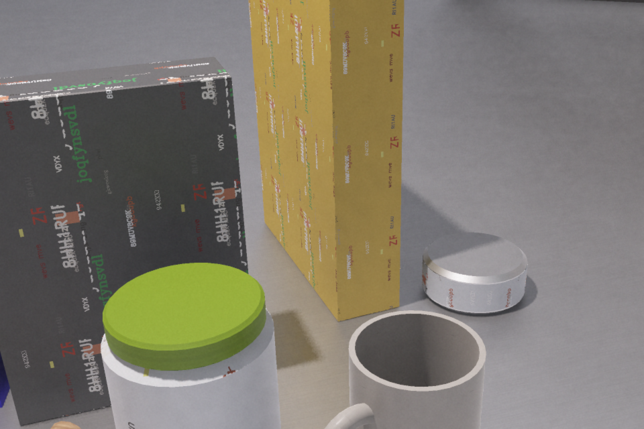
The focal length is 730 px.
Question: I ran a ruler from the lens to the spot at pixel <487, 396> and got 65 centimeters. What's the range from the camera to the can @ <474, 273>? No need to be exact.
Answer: It's 76 centimeters away.

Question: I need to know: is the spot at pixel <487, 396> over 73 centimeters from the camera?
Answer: no

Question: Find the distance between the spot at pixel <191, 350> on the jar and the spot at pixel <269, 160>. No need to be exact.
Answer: I get 49 centimeters.

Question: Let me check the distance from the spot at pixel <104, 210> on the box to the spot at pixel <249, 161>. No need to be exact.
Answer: It comes to 63 centimeters.

